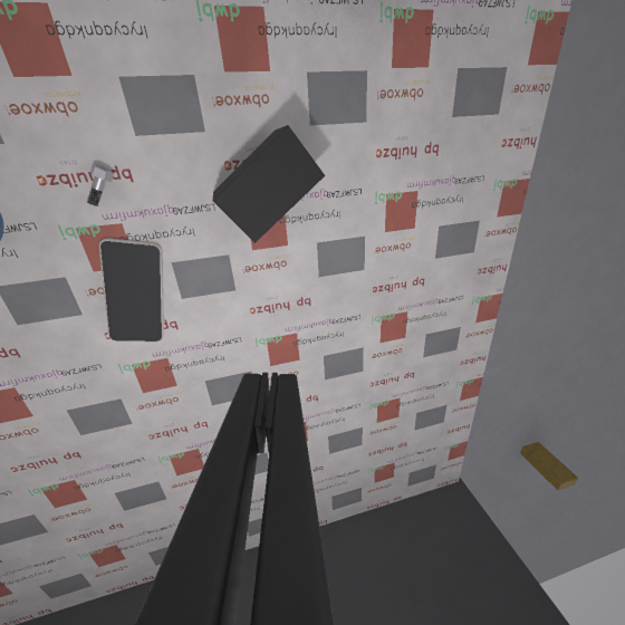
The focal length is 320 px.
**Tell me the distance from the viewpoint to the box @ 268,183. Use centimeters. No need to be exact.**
About 33 cm.

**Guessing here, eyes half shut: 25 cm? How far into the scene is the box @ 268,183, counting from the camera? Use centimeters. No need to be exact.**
About 33 cm.

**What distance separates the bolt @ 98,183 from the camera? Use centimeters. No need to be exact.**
About 36 cm.

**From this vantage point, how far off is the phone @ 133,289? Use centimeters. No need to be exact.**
About 42 cm.

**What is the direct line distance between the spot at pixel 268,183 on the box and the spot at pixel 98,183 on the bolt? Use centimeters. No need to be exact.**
About 20 cm.

